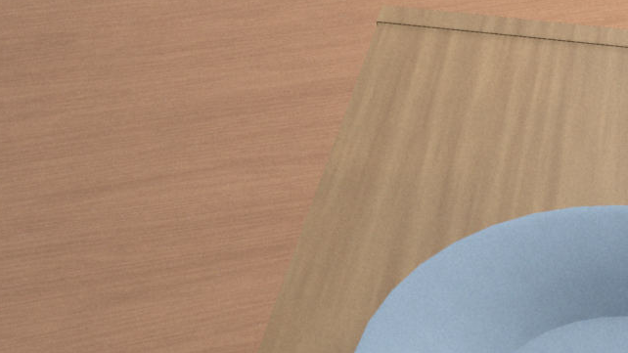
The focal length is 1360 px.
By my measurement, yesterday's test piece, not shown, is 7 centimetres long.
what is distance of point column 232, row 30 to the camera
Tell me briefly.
Point column 232, row 30 is at a depth of 138.5 centimetres.
